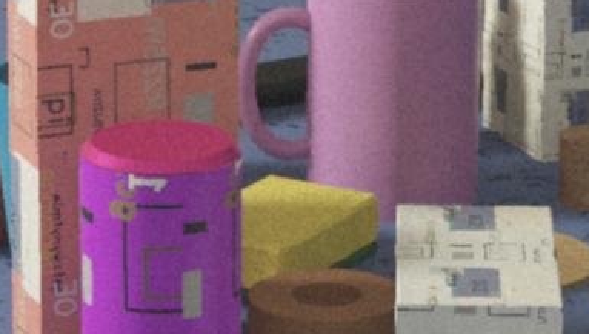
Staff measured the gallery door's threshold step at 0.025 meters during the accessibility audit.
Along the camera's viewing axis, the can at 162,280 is 1.48 meters out.
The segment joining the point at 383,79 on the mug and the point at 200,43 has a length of 0.21 meters.
